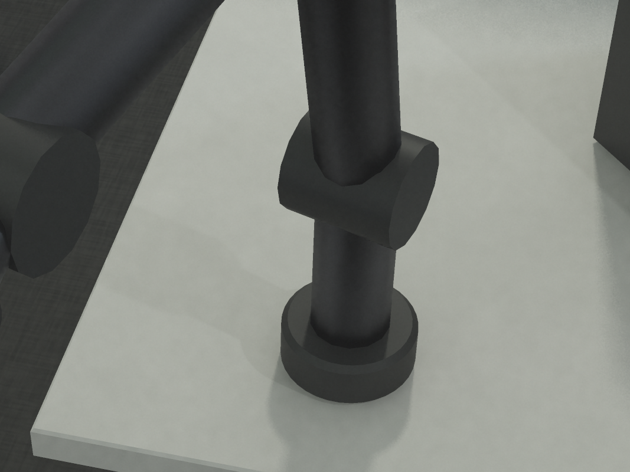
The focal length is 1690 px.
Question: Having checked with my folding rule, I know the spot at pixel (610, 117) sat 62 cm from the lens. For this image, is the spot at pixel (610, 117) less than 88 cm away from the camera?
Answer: yes

